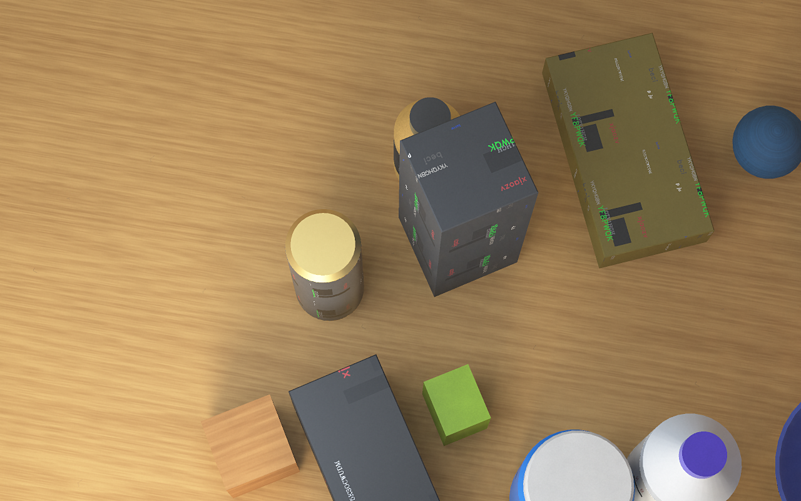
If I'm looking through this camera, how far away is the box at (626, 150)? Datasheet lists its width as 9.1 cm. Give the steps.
True span = 9.1 cm (your figure)
Edge pixels: (569, 166), (683, 133)
Span in the image = sqrt((683 - 569)^2 + (166 - 133)^2) = 119 px
Focal length ≈ 1630 px
Depth = focal length * true span / span in the image = 1630 * 9.1 / 119 = 124.6 cm
